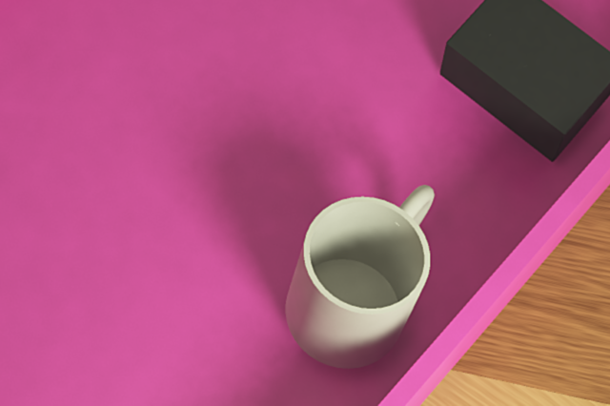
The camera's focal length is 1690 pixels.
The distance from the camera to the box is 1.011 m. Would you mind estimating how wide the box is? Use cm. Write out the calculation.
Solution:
Distance from the camera = 101.1 cm (your figure)
Edges: (468, 18), (592, 115)
Size in pixels = sqrt((592 - 468)^2 + (115 - 18)^2) = 157 px
True size = distance from the camera * size in pixels / focal length = 101.1 * 157 / 1690 = 9.4 cm
